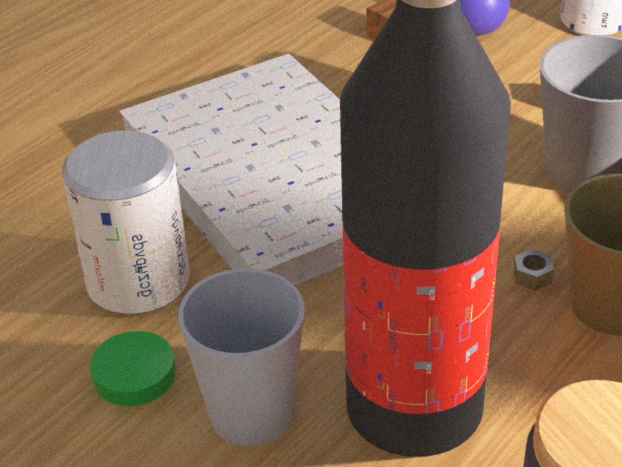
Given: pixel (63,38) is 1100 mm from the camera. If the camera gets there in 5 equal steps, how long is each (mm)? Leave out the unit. 220
